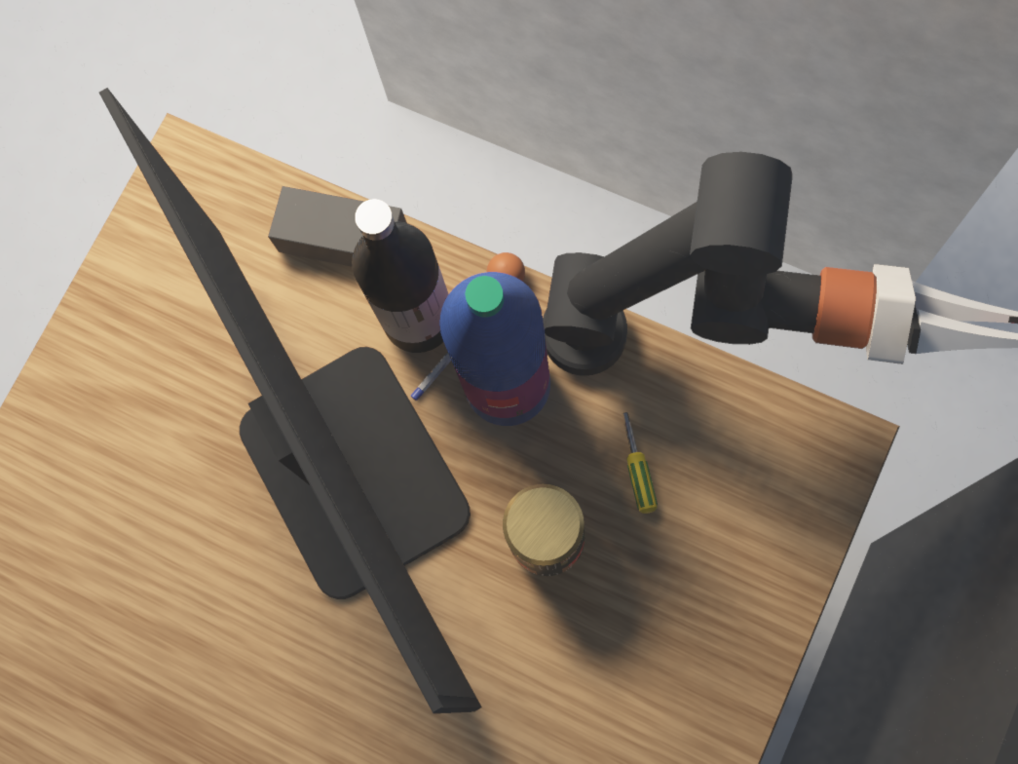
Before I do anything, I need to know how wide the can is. 2.9 inches
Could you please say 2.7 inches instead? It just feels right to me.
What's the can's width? 2.9 inches
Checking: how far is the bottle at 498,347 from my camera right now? 43.6 inches
